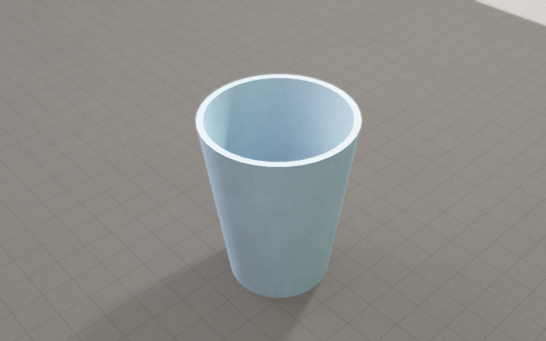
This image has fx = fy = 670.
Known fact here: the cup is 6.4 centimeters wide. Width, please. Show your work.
Real span ≈ 6.4 cm (your figure)
So the width is 6.4 cm.
